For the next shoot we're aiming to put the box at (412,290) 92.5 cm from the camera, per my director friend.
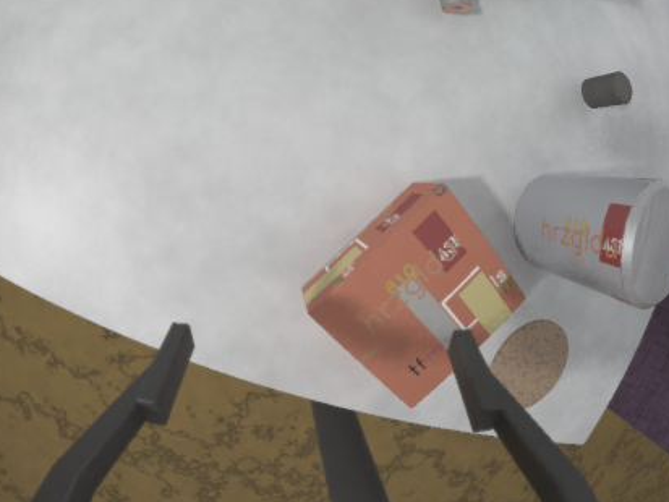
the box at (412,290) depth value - 19.8 cm
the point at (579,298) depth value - 28.1 cm
